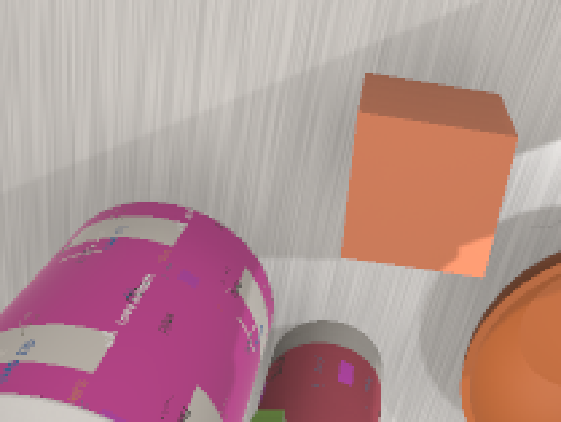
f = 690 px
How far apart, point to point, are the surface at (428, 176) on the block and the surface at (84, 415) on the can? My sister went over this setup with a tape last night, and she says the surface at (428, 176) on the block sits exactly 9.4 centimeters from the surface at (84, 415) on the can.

9.4 centimeters

